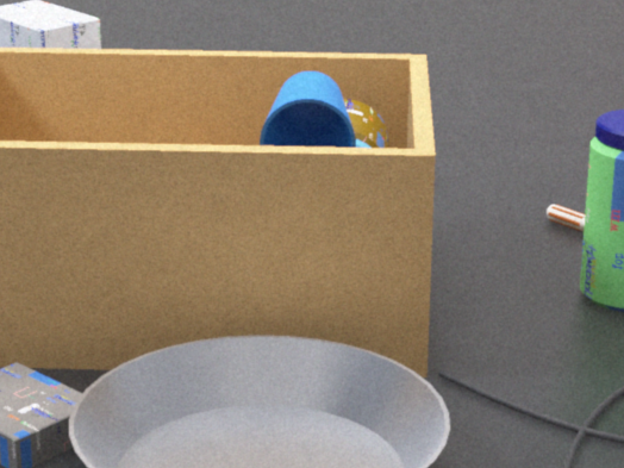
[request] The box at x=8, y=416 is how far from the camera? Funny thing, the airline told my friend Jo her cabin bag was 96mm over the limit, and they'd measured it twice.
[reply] 1063mm
